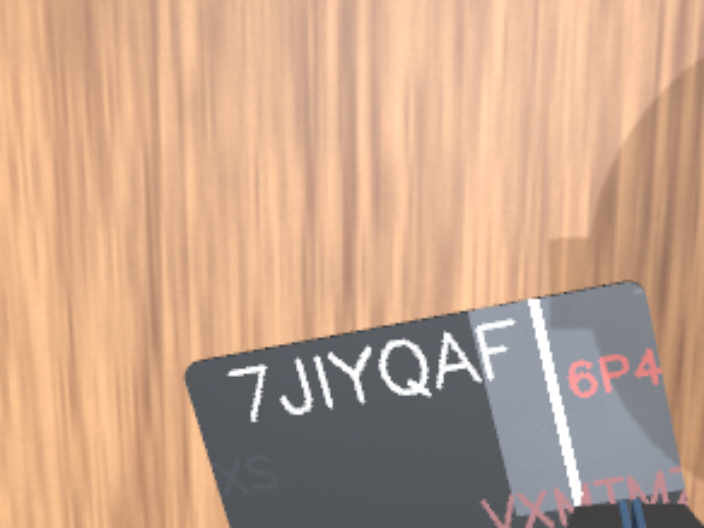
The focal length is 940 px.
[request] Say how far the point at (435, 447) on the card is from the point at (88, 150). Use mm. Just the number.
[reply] 82
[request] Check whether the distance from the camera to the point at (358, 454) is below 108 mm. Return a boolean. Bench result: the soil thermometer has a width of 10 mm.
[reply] False
